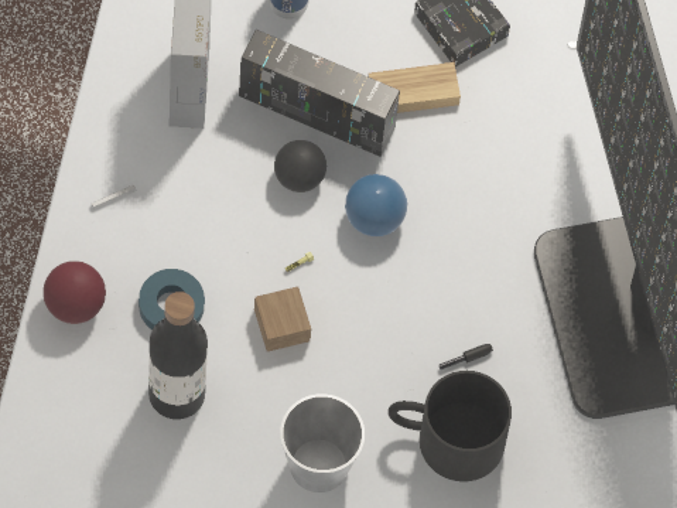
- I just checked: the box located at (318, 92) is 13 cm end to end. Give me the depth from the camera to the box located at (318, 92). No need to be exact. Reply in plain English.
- That's 336 cm.
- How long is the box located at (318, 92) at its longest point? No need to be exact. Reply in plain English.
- The answer is 13 cm.
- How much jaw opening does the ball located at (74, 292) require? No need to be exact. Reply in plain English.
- 5 cm
